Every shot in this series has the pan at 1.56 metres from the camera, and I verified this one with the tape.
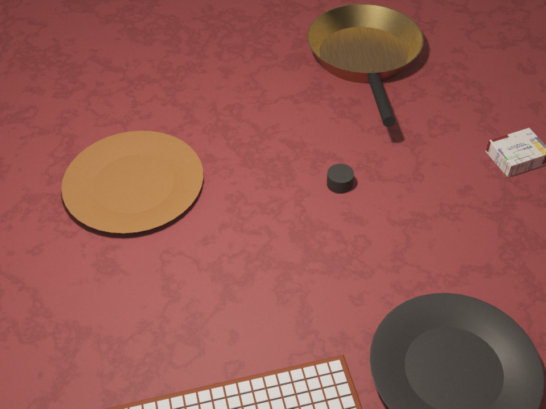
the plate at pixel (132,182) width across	0.25 metres
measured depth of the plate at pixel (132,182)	1.31 metres
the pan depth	1.56 metres
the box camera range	1.31 metres
